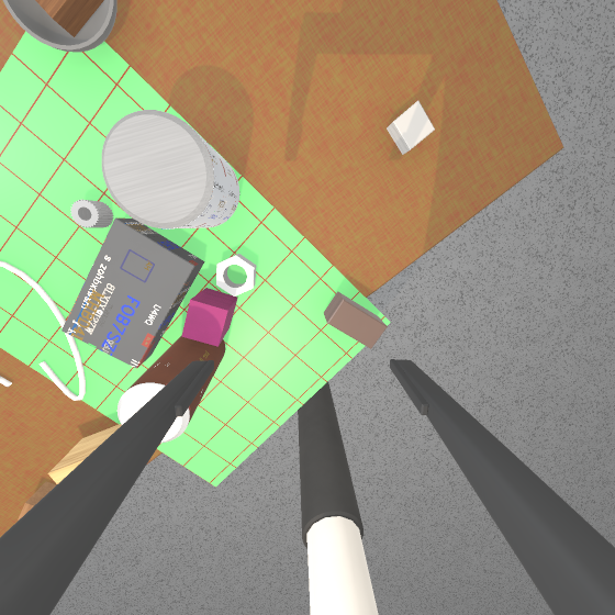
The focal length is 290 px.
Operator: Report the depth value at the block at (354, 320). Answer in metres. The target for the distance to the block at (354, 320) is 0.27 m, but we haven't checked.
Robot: Around 0.3 m.
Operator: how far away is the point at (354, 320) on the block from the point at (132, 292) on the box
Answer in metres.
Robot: Around 0.23 m.
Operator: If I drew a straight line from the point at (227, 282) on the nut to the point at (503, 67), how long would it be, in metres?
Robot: Around 0.35 m.
